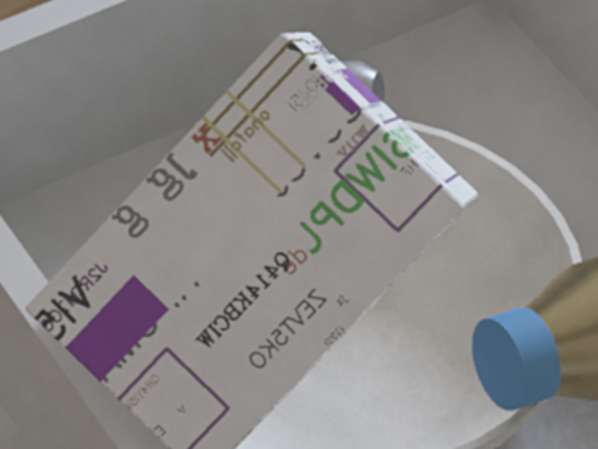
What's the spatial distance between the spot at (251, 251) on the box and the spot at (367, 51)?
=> I get 251 mm.
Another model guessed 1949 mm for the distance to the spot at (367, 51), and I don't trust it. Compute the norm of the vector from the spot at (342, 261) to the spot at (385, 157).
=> Just about 34 mm.
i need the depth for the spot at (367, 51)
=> 1211 mm, roughly.
